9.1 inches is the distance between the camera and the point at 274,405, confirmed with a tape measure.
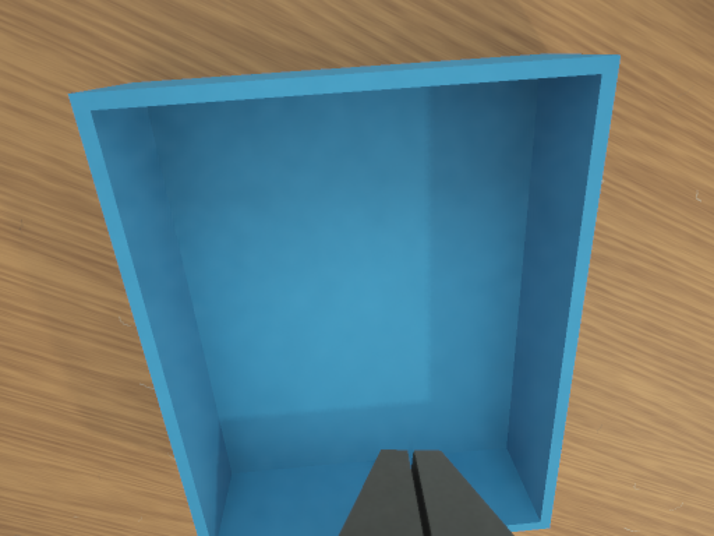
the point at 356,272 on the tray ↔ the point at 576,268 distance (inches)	3.4
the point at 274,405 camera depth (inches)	9.1
